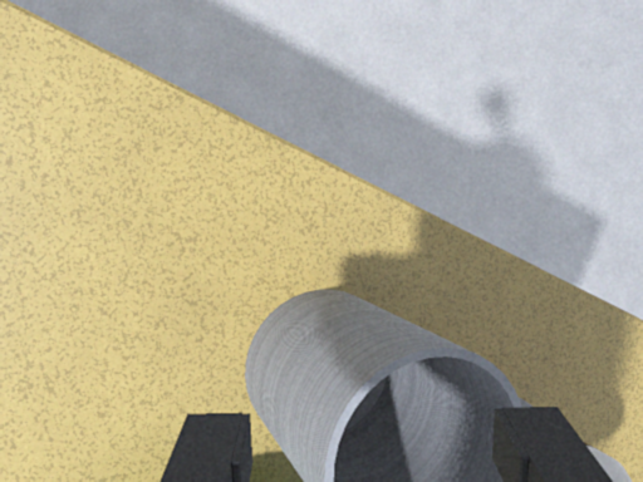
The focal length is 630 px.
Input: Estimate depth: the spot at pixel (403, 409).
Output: ~0.295 metres.
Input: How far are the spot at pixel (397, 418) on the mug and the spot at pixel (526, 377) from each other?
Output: ~0.098 metres.
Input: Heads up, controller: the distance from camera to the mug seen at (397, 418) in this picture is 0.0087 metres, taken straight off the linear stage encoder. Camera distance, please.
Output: It looks closer to 0.295 metres, so I'd double-check that 0.0087 metres.
